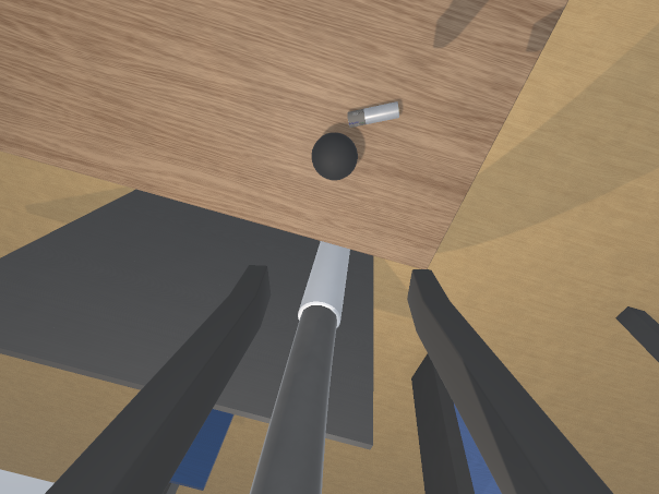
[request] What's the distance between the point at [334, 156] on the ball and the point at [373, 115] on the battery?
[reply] 8.1 cm
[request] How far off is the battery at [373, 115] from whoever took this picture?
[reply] 40 cm
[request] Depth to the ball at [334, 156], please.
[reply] 39.2 cm
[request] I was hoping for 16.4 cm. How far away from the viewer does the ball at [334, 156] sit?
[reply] 39.2 cm
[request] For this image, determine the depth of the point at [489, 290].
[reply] 131 cm
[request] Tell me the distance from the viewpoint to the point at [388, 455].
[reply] 216 cm
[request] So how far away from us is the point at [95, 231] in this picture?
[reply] 92.9 cm
